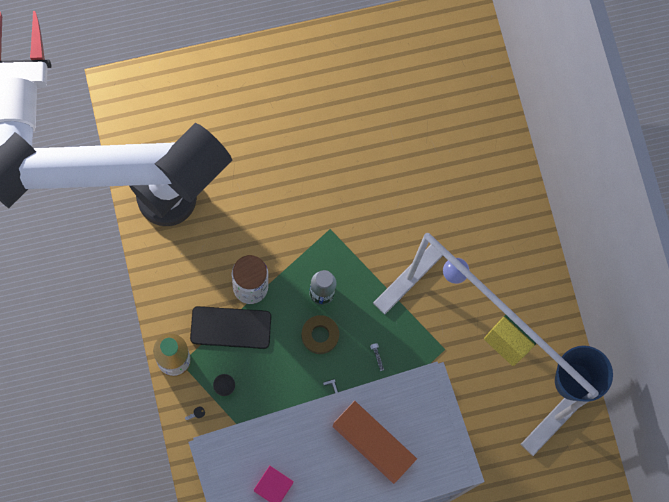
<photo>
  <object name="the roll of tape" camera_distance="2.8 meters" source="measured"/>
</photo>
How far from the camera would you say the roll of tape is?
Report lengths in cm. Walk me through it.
Depth = 280.0 cm (your figure)
Answer: 280.0 cm
